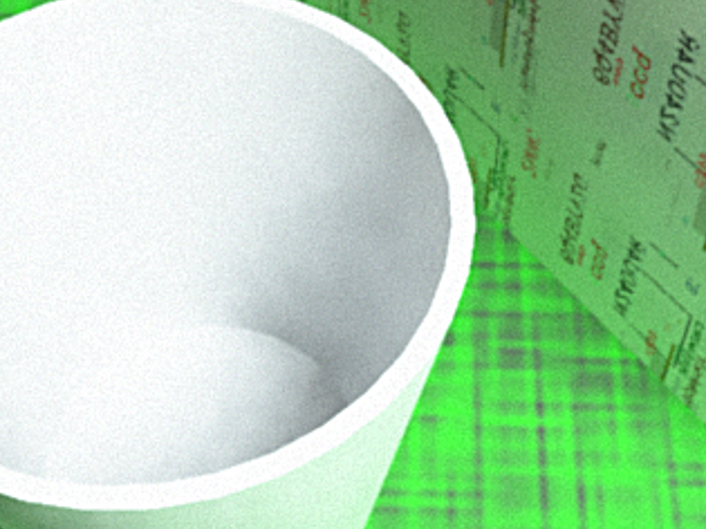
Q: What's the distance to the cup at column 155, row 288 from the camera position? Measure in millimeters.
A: 266 millimeters.
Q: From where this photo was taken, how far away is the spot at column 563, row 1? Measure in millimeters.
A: 231 millimeters.
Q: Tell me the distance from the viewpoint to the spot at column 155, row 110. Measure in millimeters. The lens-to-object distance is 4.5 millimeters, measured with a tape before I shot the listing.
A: It looks closer to 237 millimeters, so I'd double-check that 4.5 millimeters.
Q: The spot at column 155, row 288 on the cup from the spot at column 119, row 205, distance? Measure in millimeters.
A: 23 millimeters.
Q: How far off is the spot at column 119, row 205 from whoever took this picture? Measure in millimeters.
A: 249 millimeters.
